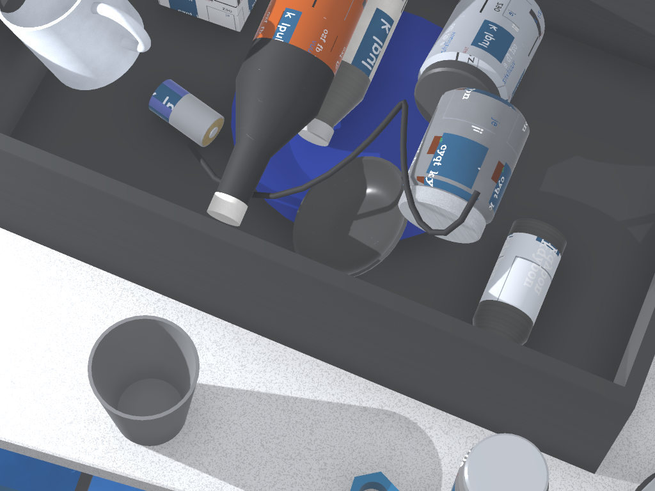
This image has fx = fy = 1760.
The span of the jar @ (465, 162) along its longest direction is 0.12 m.
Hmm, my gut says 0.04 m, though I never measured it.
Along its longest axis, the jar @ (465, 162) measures 0.12 m.
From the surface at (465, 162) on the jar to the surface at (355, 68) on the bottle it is 0.19 m.
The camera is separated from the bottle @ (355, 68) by 1.55 m.
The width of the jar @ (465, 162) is 0.08 m.
